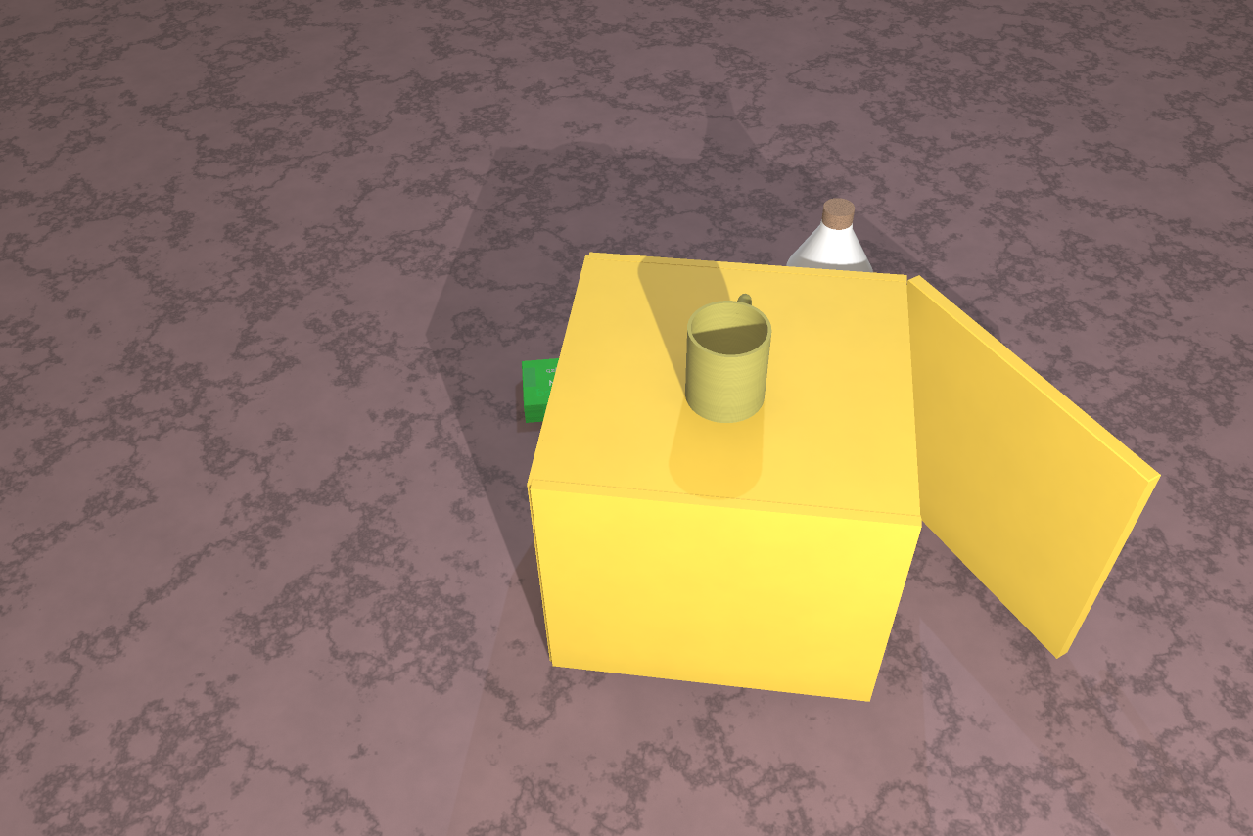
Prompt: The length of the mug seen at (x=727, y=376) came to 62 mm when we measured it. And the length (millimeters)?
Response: 62 mm

